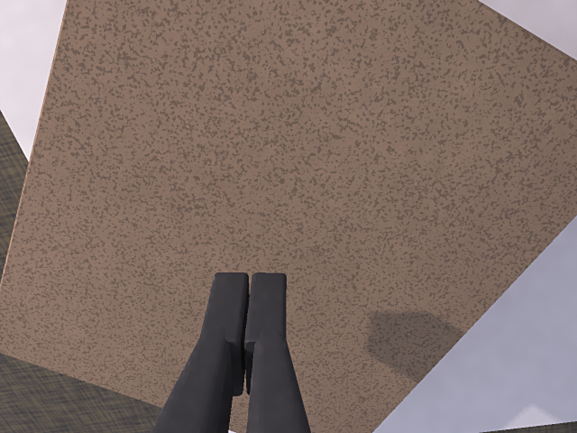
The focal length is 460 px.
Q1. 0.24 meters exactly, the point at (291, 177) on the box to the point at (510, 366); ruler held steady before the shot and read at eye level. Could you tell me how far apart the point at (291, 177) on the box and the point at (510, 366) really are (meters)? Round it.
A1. 0.24

